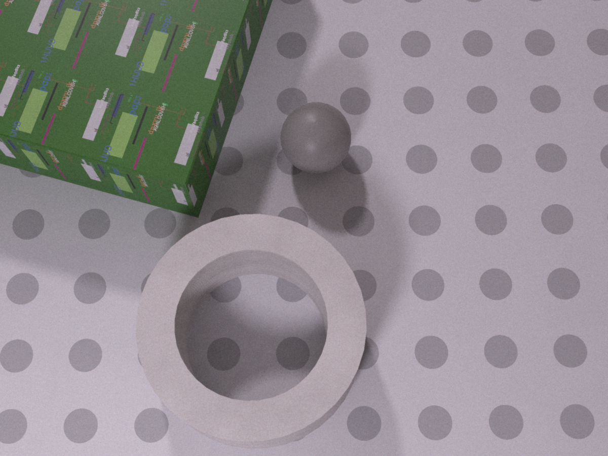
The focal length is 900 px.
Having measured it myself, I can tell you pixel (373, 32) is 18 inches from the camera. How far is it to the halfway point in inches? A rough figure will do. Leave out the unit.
9

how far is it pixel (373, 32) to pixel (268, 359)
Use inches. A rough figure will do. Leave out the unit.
7

